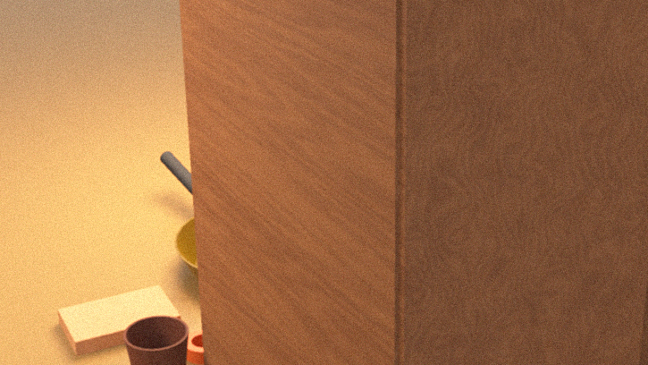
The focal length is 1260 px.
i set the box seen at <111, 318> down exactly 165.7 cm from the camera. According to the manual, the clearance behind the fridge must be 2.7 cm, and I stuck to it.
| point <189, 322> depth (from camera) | 168.4 cm |
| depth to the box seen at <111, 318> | 165.7 cm |
